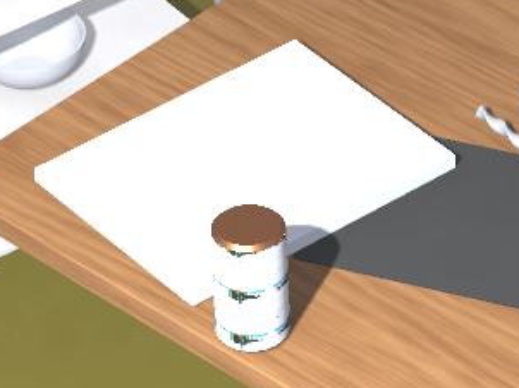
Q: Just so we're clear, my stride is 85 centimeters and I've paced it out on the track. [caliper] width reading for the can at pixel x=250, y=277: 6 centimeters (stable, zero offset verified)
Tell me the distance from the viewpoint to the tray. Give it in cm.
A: 374
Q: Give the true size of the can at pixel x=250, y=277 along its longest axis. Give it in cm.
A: 12
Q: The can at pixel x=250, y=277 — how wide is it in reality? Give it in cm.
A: 6
